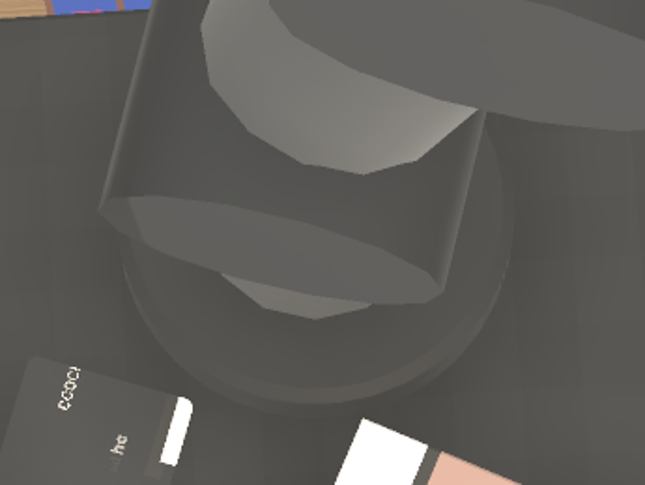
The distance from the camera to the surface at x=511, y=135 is 1.294 m.
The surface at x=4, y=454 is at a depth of 1.271 m.
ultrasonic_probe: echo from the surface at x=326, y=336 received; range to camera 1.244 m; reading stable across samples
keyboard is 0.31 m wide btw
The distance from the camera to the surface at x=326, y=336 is 1.244 m.
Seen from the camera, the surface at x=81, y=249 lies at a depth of 1.285 m.
